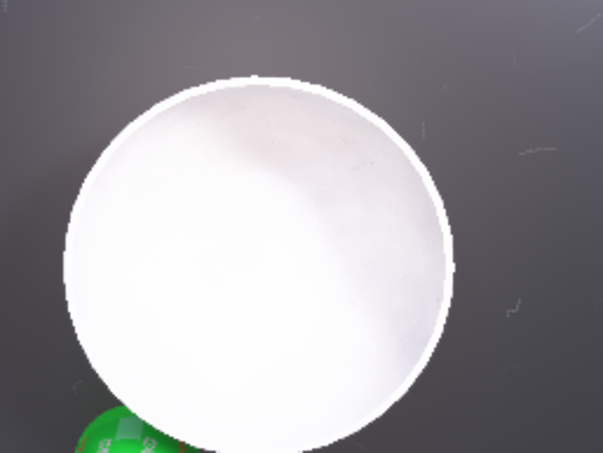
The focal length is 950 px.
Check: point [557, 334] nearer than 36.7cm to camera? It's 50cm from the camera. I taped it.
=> no
